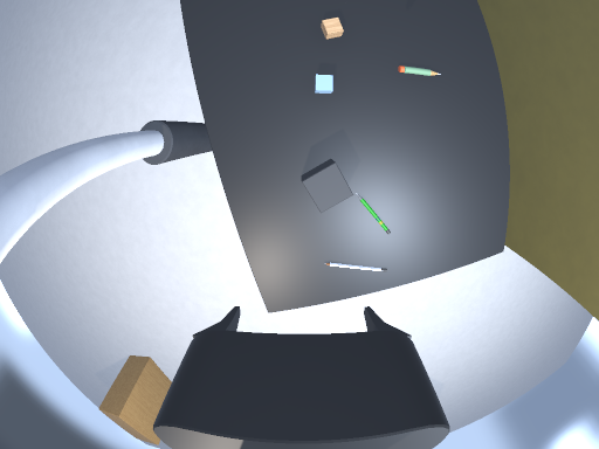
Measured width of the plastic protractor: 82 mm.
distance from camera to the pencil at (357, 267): 508 mm
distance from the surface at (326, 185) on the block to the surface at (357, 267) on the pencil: 210 mm
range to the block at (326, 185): 390 mm
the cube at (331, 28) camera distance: 322 mm
